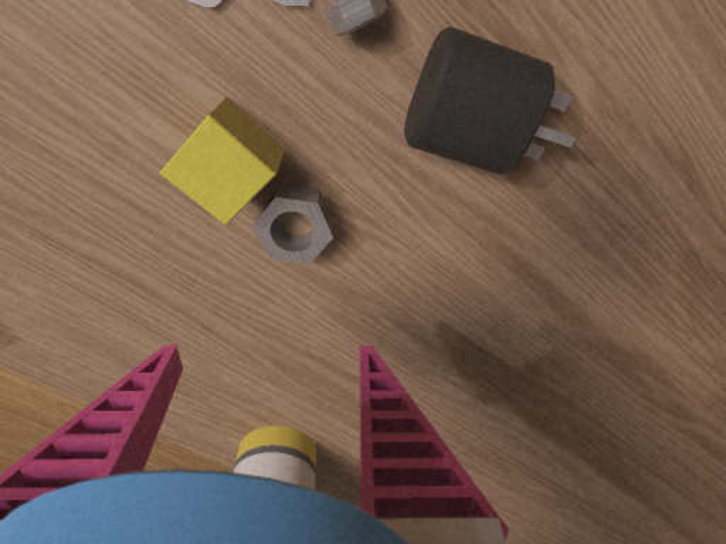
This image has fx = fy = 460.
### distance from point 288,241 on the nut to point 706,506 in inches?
Approx. 16.2 inches.

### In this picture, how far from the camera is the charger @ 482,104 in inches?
Approx. 6.5 inches.

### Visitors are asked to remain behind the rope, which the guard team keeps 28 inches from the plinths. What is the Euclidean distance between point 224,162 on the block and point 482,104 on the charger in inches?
Approx. 3.9 inches.

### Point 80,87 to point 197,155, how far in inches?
Approx. 2.6 inches.

